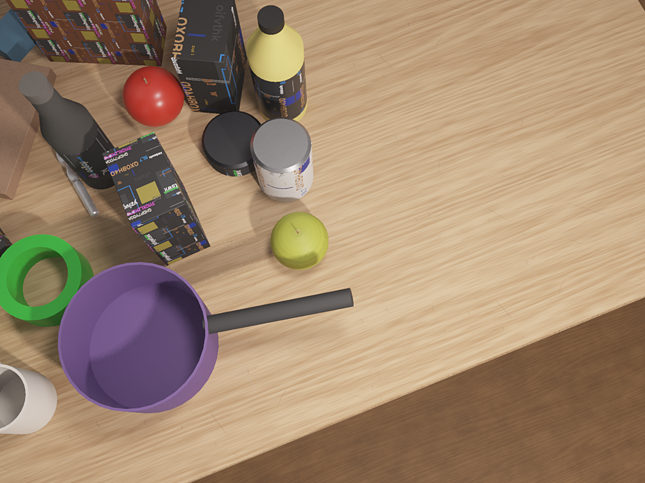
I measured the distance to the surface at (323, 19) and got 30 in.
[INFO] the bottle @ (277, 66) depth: 24.3 in
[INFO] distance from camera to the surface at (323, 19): 30 in
